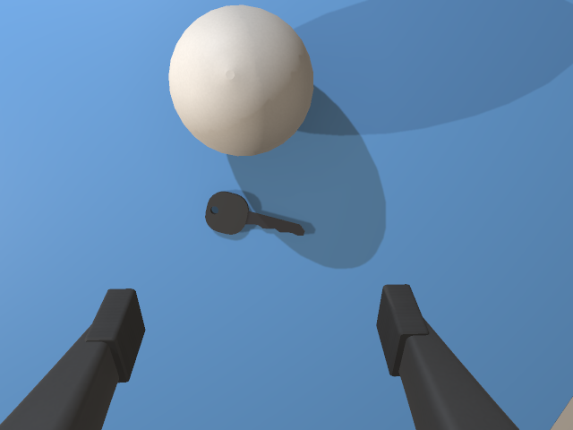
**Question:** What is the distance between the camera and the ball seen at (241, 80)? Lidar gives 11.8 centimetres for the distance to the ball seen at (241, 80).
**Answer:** 11.8 centimetres

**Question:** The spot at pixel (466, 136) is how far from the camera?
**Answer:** About 16.4 centimetres

